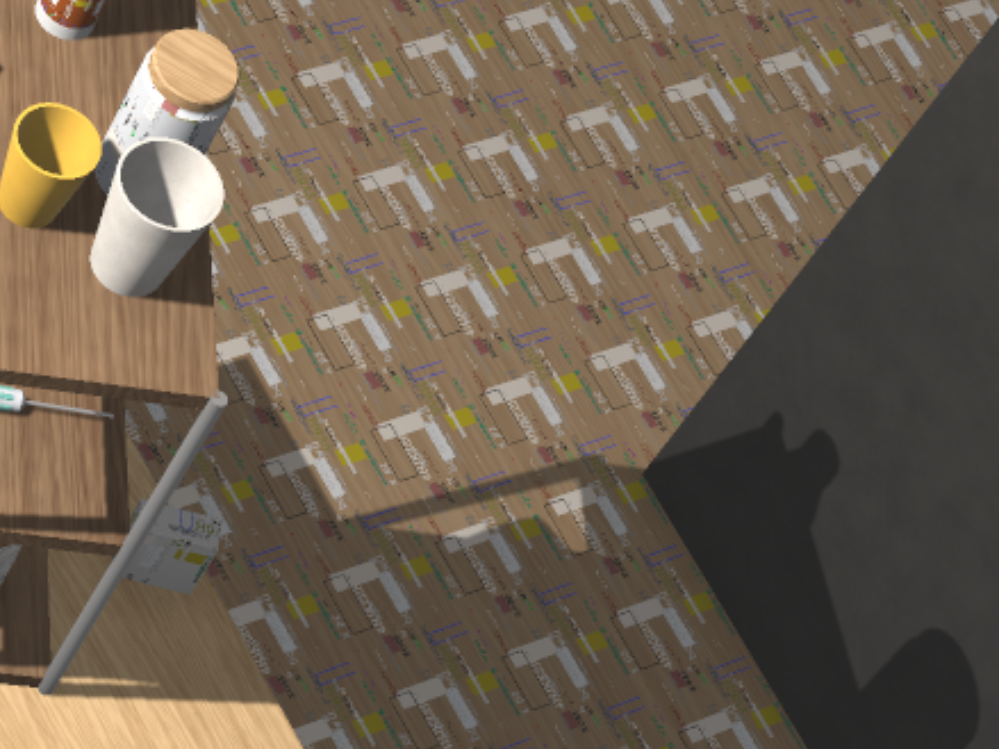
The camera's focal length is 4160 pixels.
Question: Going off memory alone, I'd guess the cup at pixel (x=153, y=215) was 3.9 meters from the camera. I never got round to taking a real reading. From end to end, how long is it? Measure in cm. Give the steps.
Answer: Distance from the camera ≈ 306.4 cm
Edge pixels: (96, 275), (196, 151)
Size in pixels = √((196 − 96)² + (275 − 151)²) = 159 px
True size = distance from the camera × size in pixels / focal length = 306.4 × 159 / 4160 = 11.7 cm
